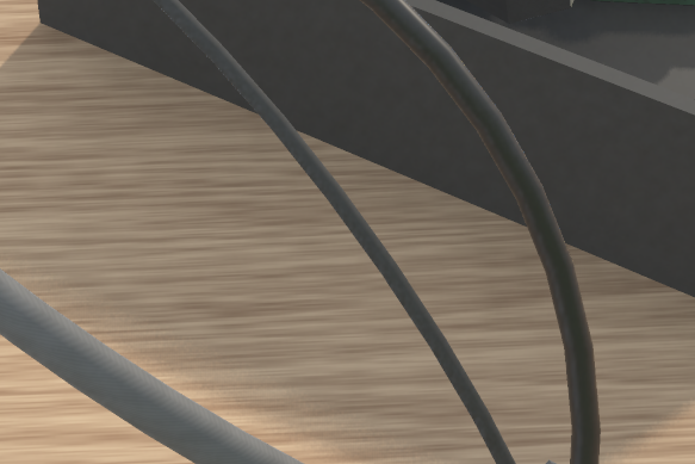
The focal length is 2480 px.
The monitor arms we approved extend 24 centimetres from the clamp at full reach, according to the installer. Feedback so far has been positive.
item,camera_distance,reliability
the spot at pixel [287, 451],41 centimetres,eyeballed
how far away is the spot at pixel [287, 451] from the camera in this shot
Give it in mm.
around 756 millimeters

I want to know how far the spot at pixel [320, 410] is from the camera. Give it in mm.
around 767 millimeters

